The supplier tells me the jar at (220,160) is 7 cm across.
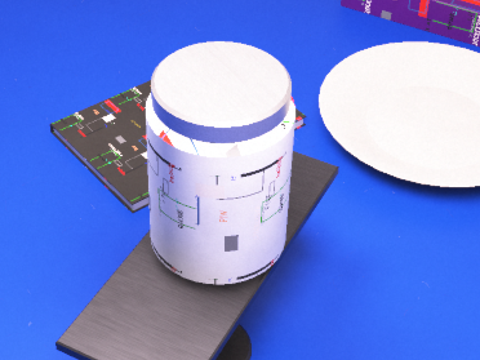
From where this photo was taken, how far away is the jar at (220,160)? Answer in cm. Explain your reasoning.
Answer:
Physical span = 7.0 cm (as stated)
Endpoints: (147, 163), (290, 163)
Apparent span = 290 - 147 = 143 px
Focal length ≈ 990 px
Distance = focal length · physical span / apparent span = 990 · 7.0 / 143 = 48.5 cm
